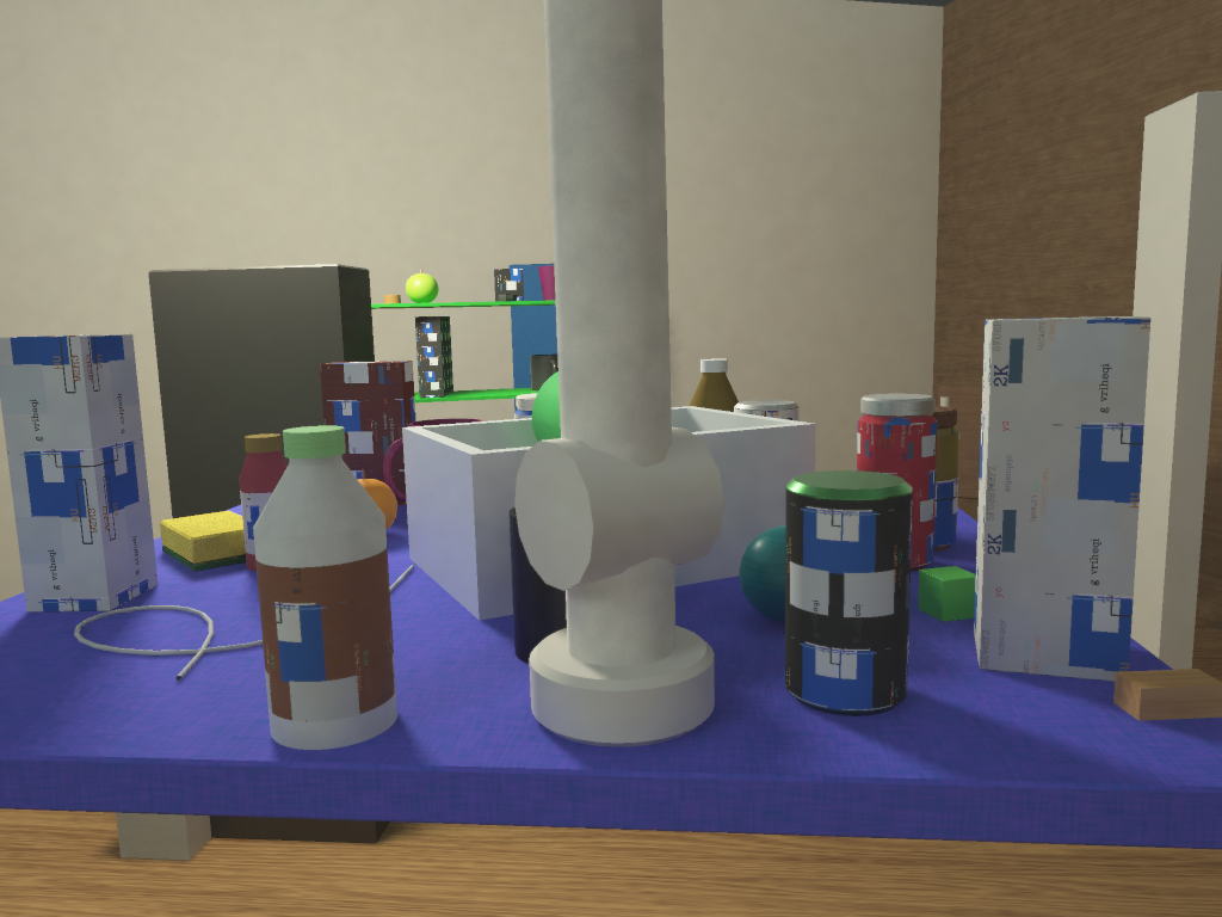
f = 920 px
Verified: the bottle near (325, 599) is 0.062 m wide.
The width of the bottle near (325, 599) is 0.062 m.
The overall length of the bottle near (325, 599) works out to 0.159 m.
